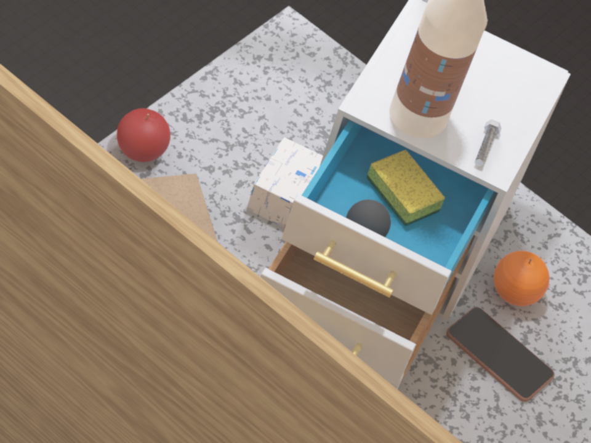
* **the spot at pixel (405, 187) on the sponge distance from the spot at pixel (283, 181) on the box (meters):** 0.25
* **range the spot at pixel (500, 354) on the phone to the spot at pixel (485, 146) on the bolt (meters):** 0.33
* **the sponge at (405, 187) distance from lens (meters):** 2.48
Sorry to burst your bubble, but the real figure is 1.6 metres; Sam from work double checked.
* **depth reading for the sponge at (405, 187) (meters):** 1.6
